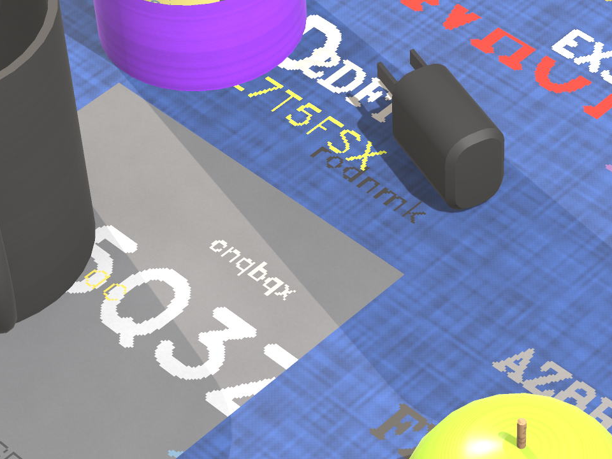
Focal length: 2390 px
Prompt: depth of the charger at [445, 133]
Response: Its depth is about 0.774 meters.

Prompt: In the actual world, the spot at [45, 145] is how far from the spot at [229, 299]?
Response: 0.083 meters or so.

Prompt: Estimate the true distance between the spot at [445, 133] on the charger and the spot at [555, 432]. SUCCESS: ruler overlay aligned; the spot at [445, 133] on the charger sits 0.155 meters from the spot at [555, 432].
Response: Based on your figure, 0.155 meters.

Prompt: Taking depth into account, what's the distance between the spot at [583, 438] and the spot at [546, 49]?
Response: 0.233 meters

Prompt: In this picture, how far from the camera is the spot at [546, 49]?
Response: 0.848 meters.

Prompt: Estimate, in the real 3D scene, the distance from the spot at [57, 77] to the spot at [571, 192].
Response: I get 0.182 meters.

